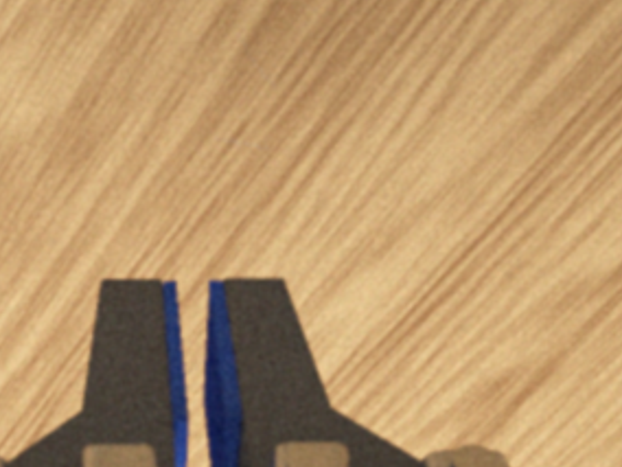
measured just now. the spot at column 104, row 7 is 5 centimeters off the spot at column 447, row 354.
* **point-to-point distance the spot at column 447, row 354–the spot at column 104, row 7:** 5 centimeters
